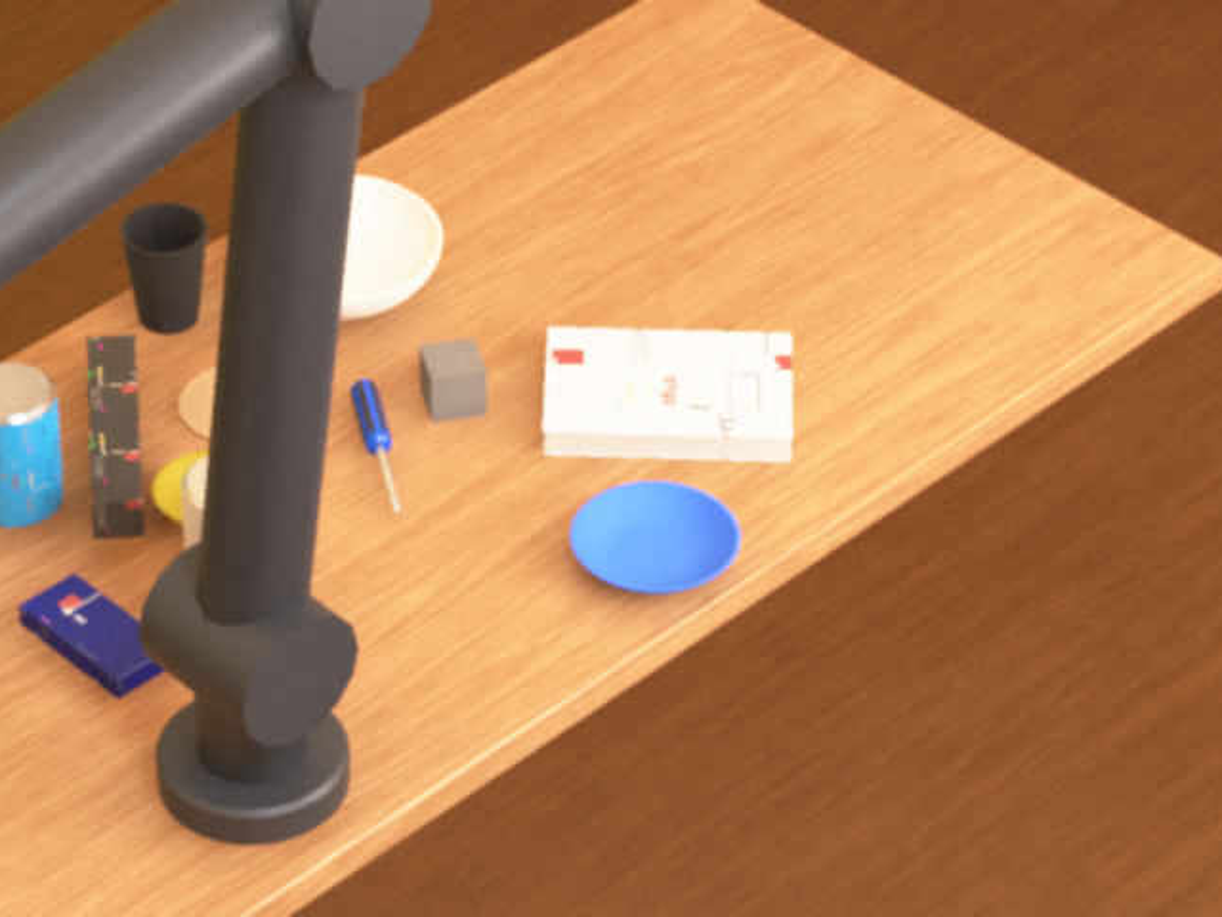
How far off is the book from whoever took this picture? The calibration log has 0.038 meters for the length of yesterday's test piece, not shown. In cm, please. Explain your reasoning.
Physical size ≈ 19.3 cm
Edges: (546, 391), (792, 397)
Size in the image = √((792 − 546)² + (397 − 391)²) = 246 px
Focal length ≈ 4810 px
Depth = focal length × physical size ÷ size in the image = 4810 × 19.3 ÷ 246 = 377.4 cm
